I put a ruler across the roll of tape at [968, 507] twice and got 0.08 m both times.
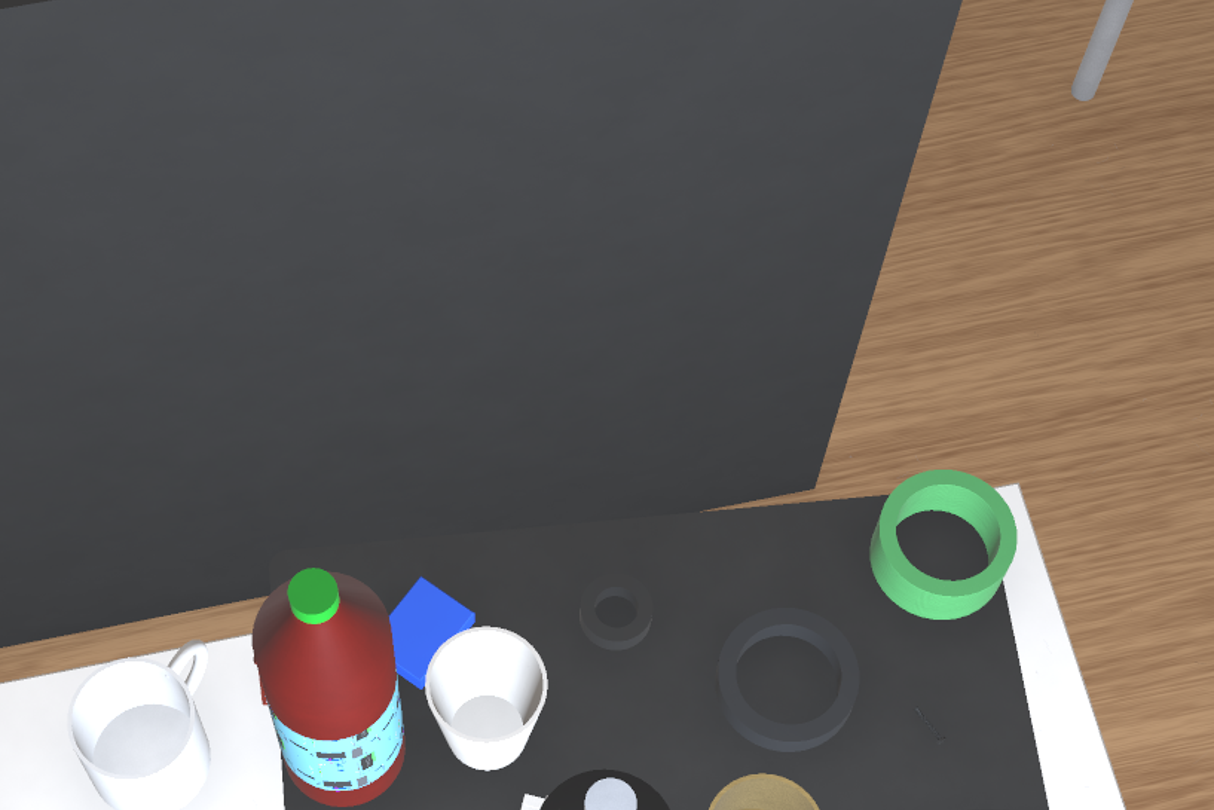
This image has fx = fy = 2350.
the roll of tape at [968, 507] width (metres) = 0.08
